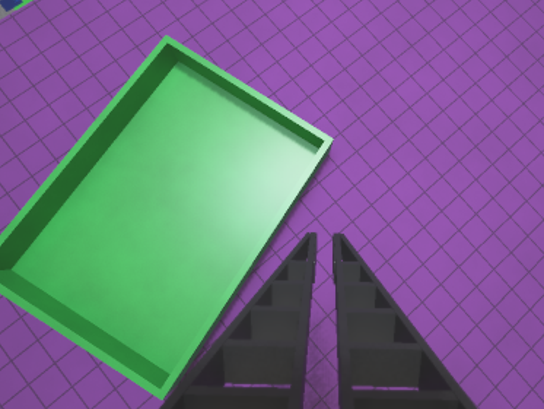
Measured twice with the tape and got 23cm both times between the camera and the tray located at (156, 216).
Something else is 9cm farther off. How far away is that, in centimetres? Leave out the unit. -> 32
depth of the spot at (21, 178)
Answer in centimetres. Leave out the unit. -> 24.3
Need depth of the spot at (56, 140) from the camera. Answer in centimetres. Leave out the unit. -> 24.5
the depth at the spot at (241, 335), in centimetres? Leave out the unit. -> 7.2
